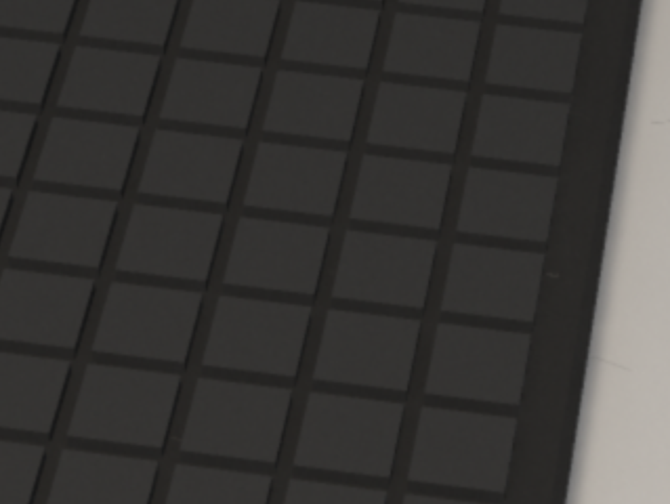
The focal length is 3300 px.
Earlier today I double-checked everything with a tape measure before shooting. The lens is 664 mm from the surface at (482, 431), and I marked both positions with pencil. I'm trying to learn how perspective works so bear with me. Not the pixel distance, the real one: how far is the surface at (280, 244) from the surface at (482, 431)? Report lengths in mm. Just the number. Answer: 66
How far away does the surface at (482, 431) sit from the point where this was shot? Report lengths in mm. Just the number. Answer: 664
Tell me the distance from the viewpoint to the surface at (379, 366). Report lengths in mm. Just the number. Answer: 676
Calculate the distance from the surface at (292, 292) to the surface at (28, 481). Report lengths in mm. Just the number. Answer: 73
